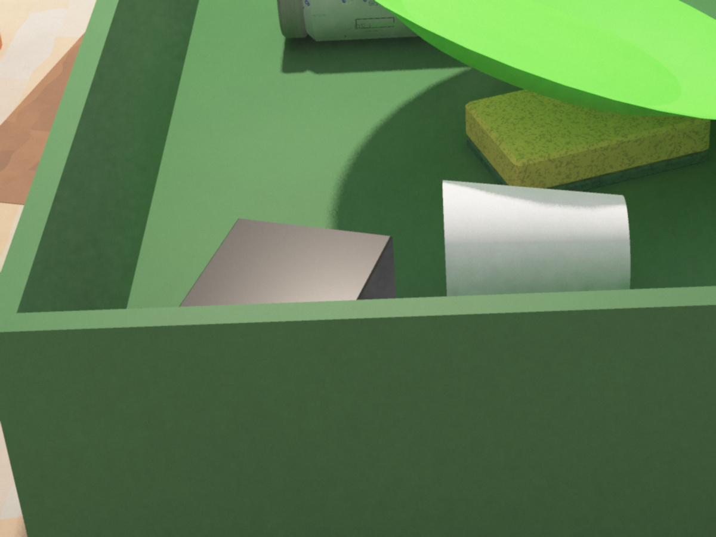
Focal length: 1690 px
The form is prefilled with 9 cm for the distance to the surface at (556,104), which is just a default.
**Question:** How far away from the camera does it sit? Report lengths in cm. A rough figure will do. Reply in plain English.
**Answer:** That's 89 cm.

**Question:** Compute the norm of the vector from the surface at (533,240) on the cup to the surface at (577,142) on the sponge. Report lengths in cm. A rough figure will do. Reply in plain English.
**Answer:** Close to 14 cm.

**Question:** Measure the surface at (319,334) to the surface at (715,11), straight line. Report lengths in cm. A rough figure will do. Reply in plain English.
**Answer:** About 52 cm, straight-line.

